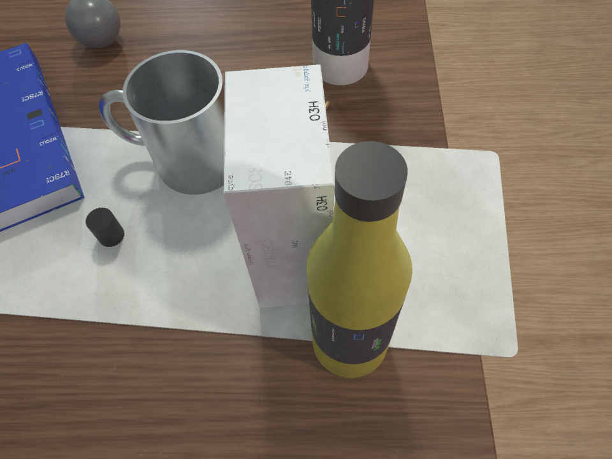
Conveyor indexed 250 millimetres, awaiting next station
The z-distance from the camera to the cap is 442 millimetres.
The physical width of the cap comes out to 23 millimetres.
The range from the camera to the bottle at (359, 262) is 255 millimetres.
